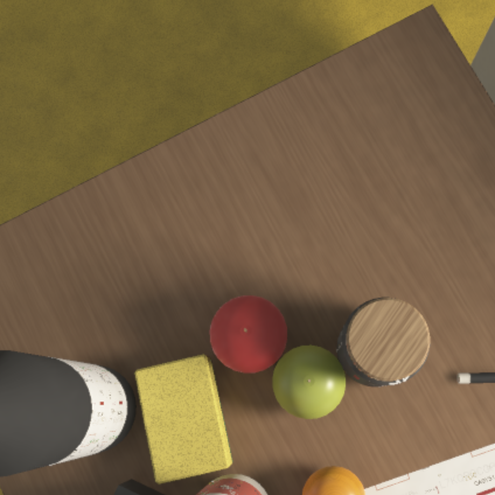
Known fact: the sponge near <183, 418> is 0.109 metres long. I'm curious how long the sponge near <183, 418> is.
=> 0.109 metres
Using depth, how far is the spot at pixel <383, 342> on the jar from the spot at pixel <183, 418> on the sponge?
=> approximately 0.214 metres
